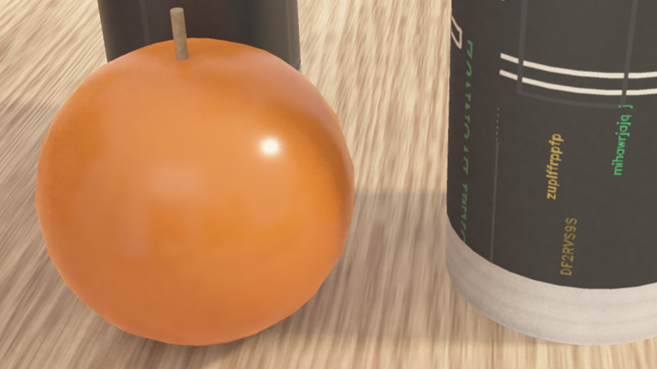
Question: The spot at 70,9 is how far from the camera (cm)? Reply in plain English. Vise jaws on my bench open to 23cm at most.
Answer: 39.2cm or so.

